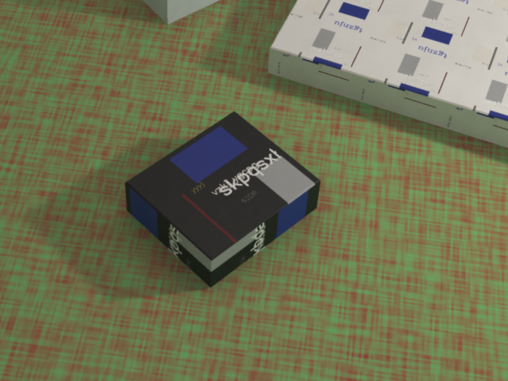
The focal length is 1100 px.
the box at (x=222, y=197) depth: 59.2 cm
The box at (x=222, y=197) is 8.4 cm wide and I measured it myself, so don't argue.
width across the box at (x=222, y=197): 8.4 cm
